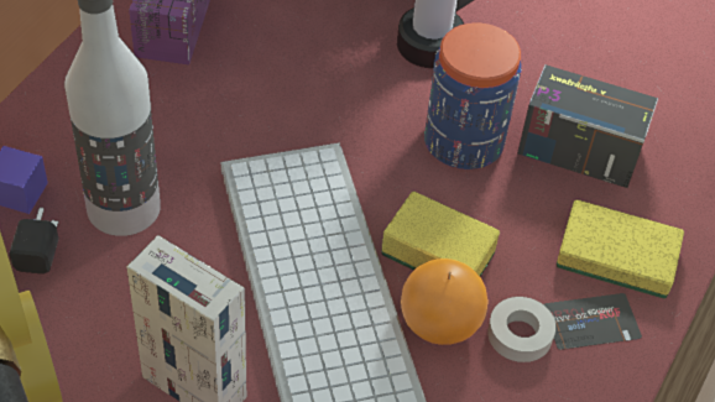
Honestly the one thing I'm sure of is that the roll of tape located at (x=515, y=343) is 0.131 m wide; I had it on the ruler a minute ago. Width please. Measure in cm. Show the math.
Real span ≈ 13.1 cm (from the question)
There's nothing to calculate: the width is 13.1 cm.
